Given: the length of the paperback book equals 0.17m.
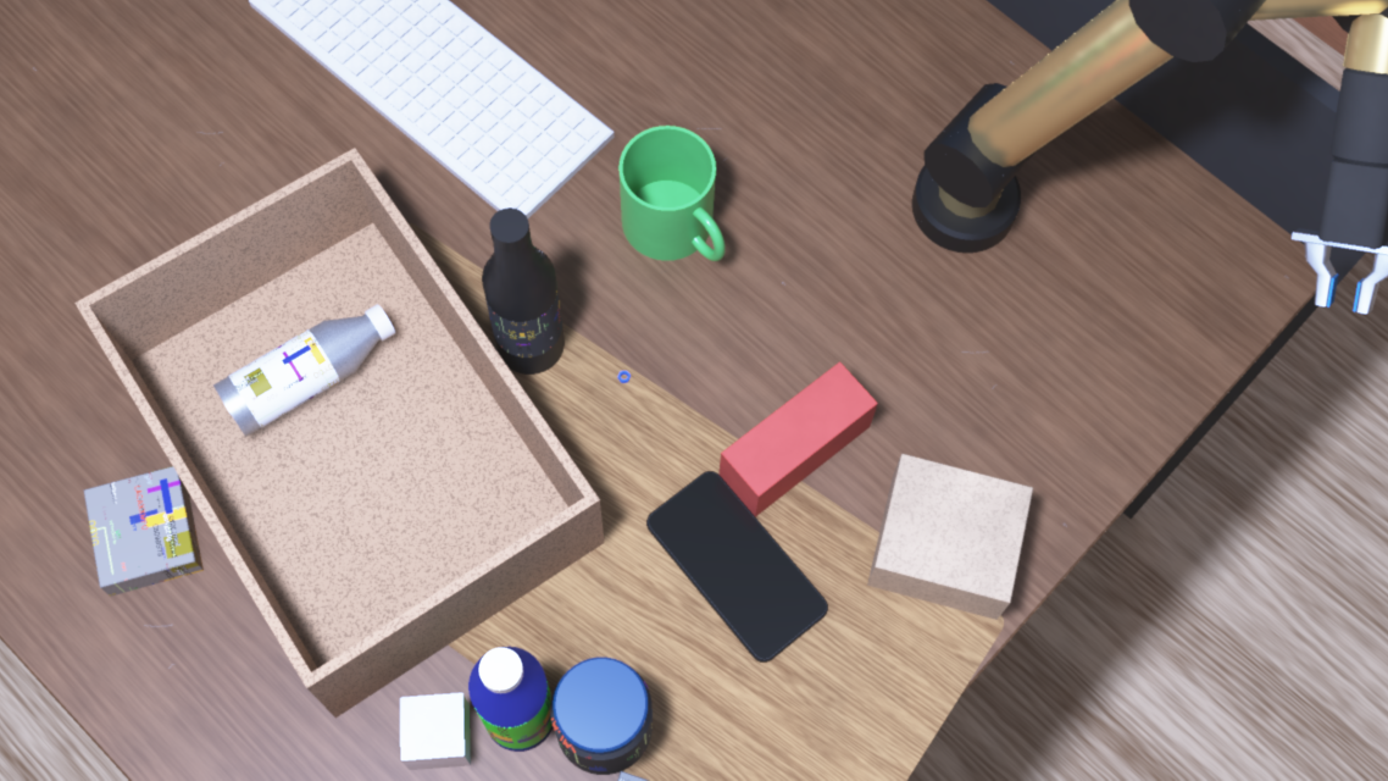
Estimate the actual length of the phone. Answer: I'd say 0.16m.
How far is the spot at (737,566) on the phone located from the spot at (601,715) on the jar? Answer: My estimate is 0.2m.
